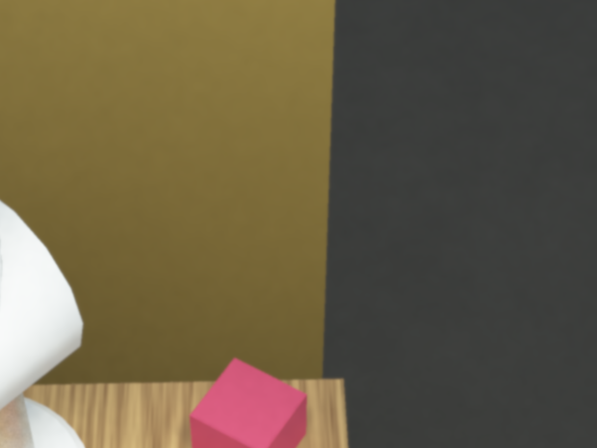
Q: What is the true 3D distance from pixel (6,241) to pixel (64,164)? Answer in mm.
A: 500mm
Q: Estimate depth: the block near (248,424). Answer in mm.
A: 762mm
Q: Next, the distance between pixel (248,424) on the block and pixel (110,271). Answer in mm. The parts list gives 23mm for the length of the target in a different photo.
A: 474mm
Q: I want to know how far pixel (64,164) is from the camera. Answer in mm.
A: 1122mm
